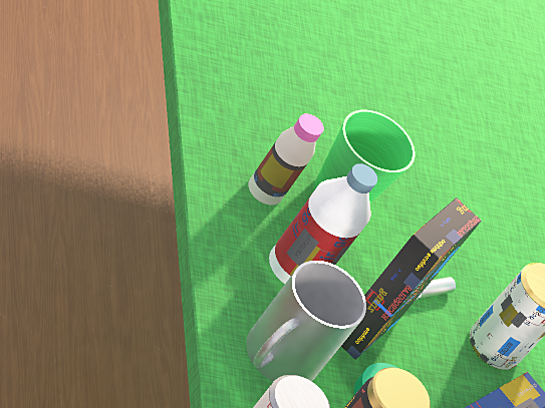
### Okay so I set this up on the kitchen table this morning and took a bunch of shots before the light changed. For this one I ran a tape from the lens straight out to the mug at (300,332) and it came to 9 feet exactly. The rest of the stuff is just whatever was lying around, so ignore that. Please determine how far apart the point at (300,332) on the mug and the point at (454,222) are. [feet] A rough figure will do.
~1 foot.

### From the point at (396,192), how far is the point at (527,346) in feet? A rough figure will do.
~1 foot.

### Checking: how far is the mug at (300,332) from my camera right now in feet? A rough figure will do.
9 feet.

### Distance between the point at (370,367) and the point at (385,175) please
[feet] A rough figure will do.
~1 foot.

